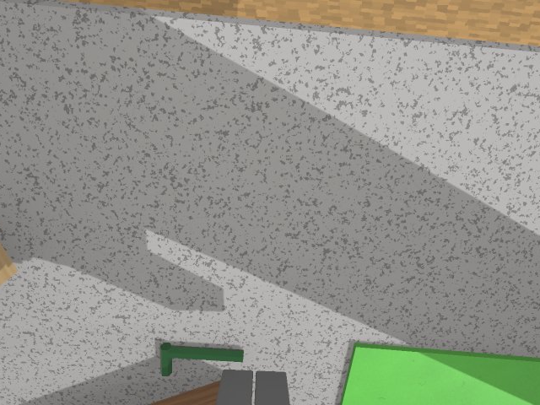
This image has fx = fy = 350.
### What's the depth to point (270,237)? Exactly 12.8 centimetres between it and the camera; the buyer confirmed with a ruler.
12.8 centimetres.

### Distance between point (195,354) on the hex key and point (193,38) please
11.7 centimetres.

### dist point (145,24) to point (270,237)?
8 centimetres.

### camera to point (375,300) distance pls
13.8 centimetres.

